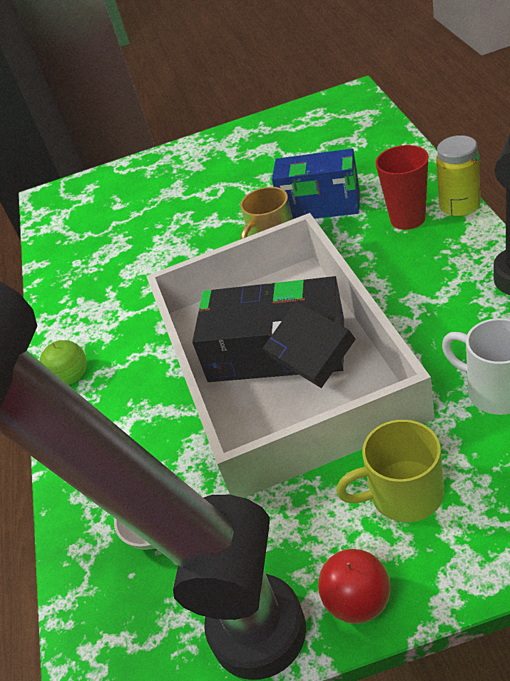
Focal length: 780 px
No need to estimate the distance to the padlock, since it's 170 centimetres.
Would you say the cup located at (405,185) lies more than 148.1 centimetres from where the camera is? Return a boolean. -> false
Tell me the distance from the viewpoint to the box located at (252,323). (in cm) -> 100.4 centimetres
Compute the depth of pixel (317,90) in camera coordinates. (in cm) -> 287.1 centimetres
